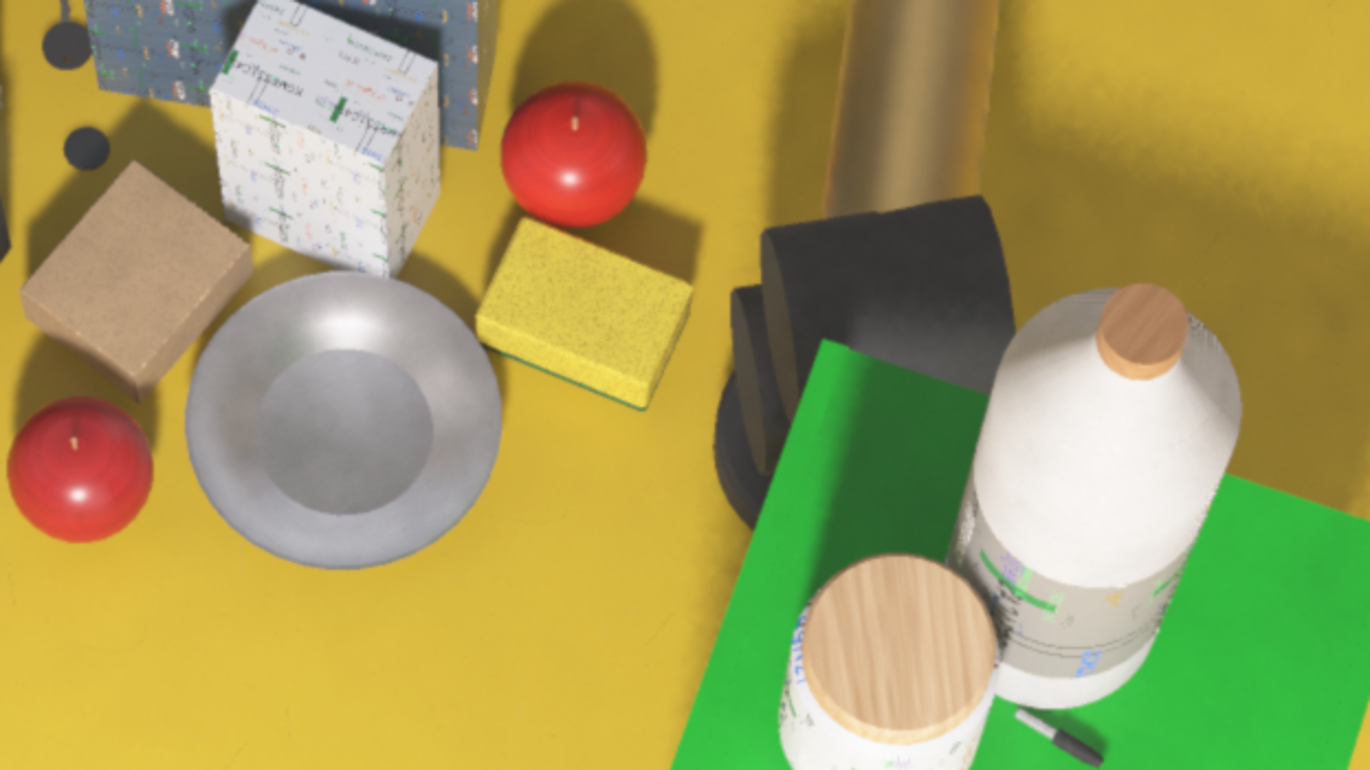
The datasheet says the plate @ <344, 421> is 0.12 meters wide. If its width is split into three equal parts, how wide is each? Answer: 0.04 meters
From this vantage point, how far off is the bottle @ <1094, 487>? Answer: 1.34 meters
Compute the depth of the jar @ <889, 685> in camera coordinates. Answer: 1.42 meters
